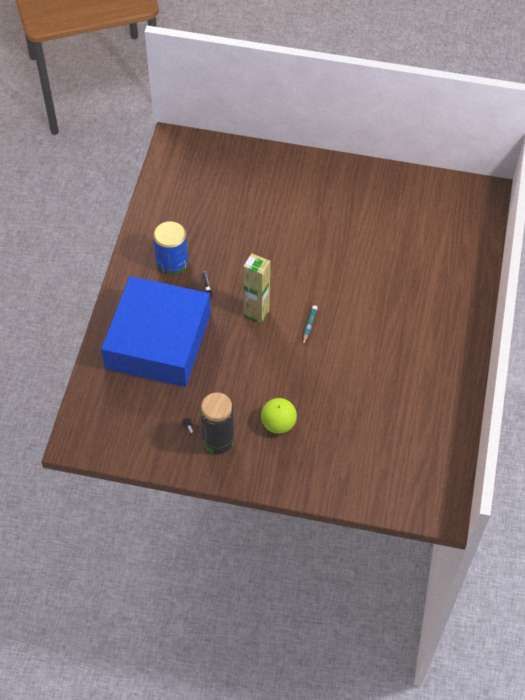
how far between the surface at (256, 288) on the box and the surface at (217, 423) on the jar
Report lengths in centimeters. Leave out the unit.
34
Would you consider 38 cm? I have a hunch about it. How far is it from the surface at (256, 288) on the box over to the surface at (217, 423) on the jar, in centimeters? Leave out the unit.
34
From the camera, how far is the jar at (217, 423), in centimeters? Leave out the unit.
241
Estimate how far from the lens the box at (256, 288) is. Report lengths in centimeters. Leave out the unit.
259
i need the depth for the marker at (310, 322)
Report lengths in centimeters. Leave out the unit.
268
